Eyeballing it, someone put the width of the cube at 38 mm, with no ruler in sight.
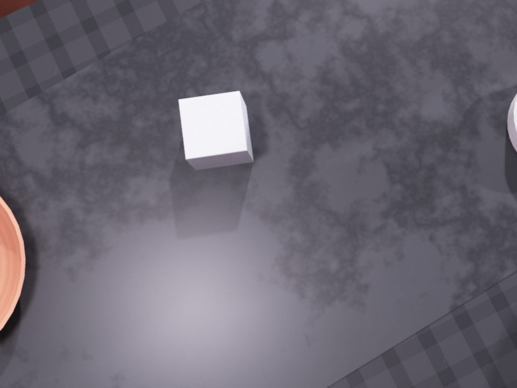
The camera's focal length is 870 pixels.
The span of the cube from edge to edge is 49 mm.
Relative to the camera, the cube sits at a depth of 650 mm.
